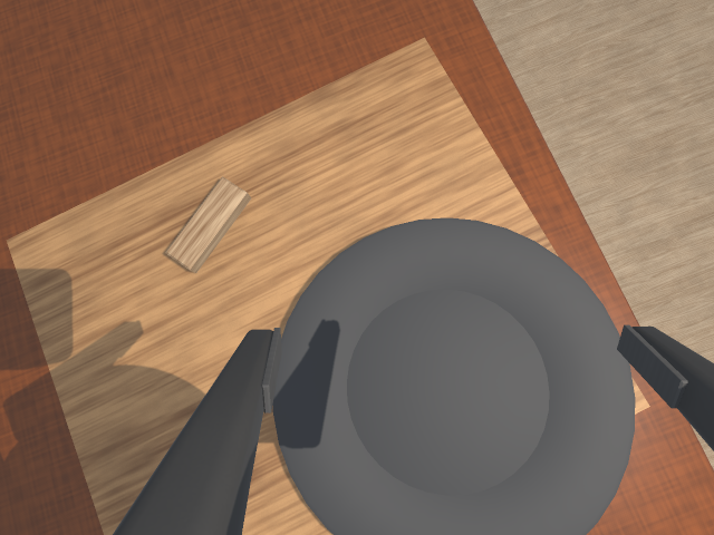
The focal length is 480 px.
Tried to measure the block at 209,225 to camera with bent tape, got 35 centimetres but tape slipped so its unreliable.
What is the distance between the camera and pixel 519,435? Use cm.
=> 36.3 centimetres
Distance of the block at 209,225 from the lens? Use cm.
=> 39.7 centimetres
